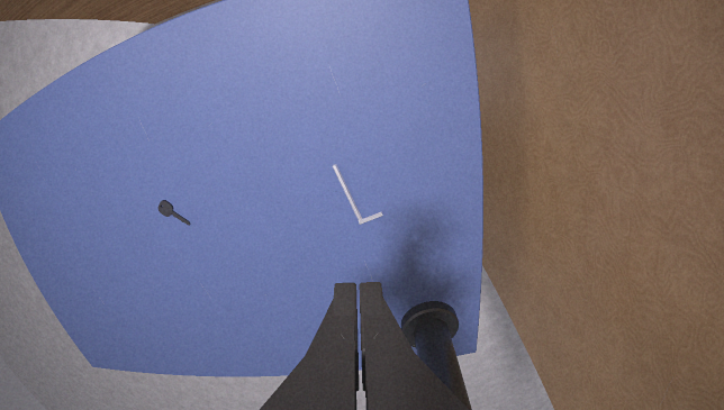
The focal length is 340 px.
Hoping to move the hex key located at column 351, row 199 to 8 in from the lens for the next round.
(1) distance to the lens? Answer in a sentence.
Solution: The range from the camera to the hex key located at column 351, row 199 is 16.2 in.
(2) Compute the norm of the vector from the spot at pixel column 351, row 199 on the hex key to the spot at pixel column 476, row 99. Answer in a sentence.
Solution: The direct distance between the spot at pixel column 351, row 199 on the hex key and the spot at pixel column 476, row 99 works out to 7.6 in.
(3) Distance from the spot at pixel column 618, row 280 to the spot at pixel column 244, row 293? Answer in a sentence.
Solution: Measured in 3D, the distance from the spot at pixel column 244, row 293 to the spot at pixel column 618, row 280 is 19.2 in.
